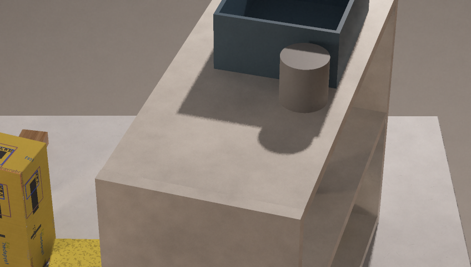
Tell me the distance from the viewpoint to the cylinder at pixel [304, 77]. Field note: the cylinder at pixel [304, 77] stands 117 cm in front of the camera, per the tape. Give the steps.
Distance from the camera = 117.0 cm (as stated)
There's nothing to calculate: the depth is 117.0 cm.
